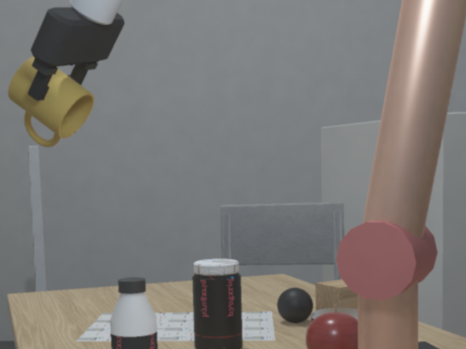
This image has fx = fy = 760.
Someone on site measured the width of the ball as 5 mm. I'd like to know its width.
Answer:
Roughly 5 cm. The 5 mm figure must have the wrong number or unit.
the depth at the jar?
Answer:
102 cm
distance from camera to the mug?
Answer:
97 cm
